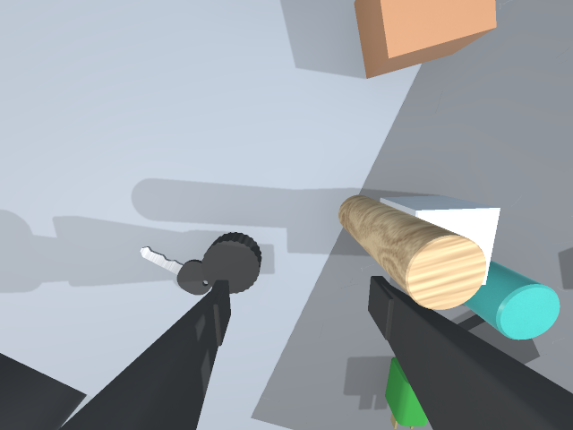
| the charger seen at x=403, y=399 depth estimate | 16 centimeters |
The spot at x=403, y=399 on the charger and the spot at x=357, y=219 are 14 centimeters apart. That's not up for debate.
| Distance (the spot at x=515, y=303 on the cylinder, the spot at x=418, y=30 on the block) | 15 centimeters |
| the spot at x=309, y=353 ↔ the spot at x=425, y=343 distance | 12 centimeters |
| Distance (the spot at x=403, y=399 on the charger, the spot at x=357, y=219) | 14 centimeters |
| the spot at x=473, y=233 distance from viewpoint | 11 centimeters |
